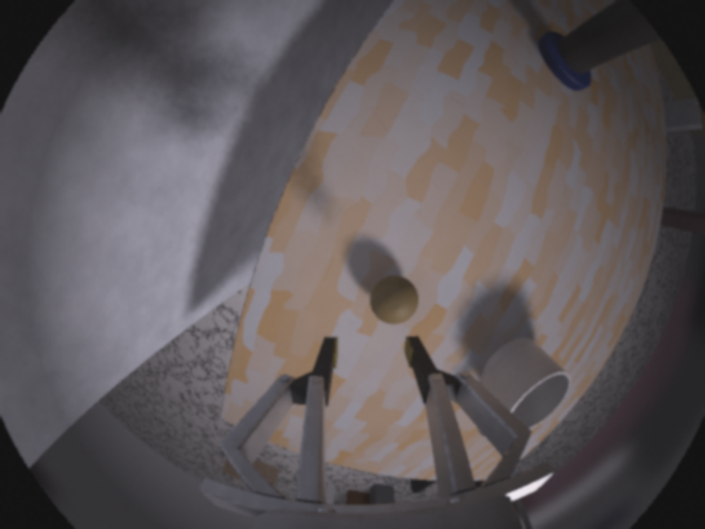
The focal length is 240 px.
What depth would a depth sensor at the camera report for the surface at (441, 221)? Around 20.6cm.
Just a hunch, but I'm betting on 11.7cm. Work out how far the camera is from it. Around 20.6cm.
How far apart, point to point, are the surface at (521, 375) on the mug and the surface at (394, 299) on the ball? Around 16.3cm.
